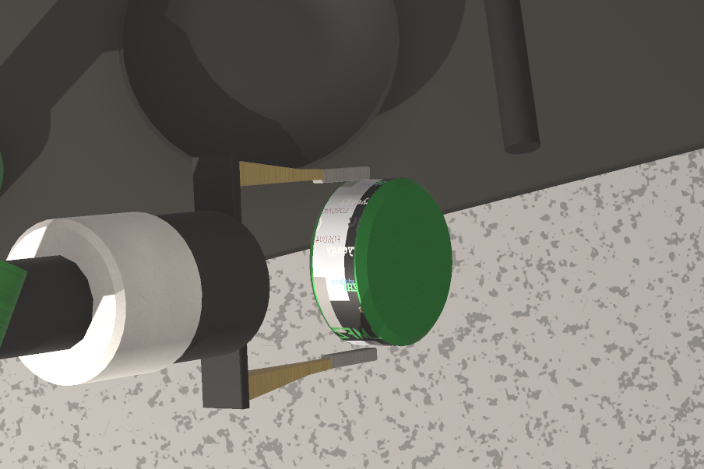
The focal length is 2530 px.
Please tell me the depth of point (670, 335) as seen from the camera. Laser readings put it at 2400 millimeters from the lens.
That's 2400 millimeters.
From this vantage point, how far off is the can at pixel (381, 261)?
The camera is 1271 millimeters from the can at pixel (381, 261).
